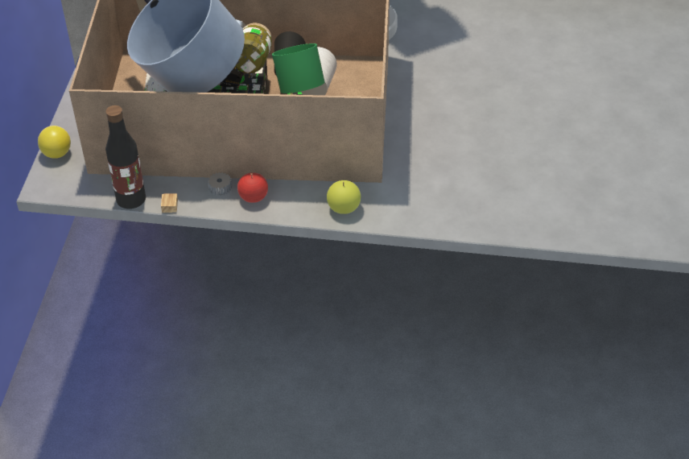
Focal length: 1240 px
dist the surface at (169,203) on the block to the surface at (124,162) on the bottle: 0.13 m
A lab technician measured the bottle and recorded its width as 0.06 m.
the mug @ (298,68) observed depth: 2.53 m
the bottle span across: 0.06 m
